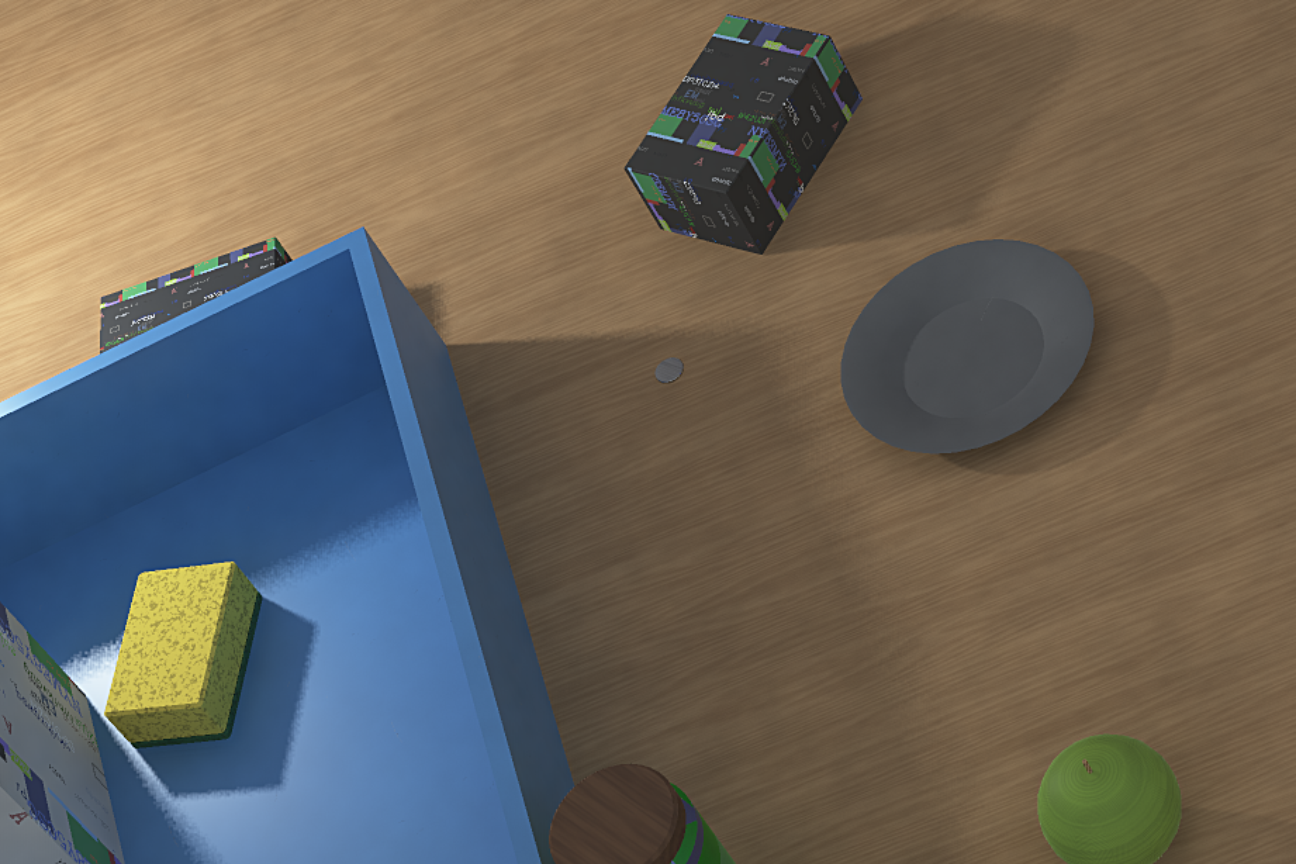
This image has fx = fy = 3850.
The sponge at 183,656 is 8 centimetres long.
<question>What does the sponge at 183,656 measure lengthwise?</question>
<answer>8 centimetres.</answer>
